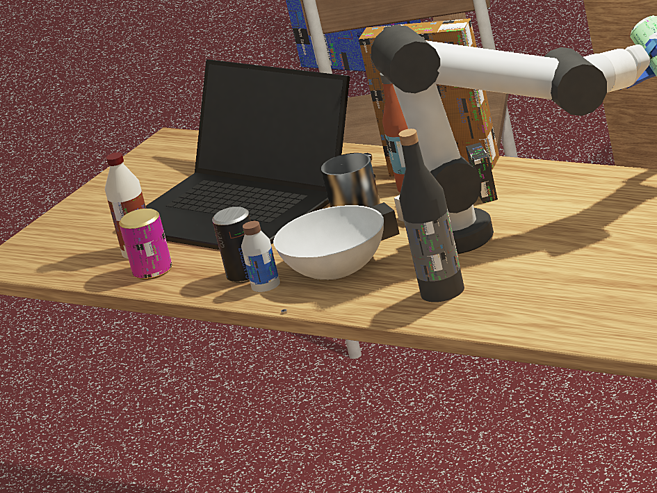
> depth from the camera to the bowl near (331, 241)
About 18.5ft from the camera.
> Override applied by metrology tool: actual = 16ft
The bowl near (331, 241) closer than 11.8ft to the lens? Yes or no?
No.
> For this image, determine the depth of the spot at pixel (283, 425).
That's 19.6ft.
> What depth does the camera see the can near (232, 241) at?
The depth is 15.8ft.
